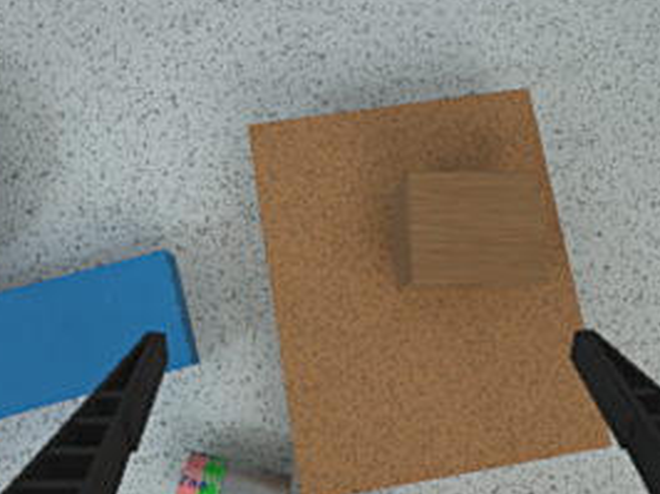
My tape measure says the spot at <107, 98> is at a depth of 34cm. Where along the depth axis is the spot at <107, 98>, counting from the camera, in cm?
Using the given value, 34 centimetres.
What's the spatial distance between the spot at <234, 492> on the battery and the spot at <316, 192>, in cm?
I get 14.3 centimetres.
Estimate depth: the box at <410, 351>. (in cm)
29 centimetres.
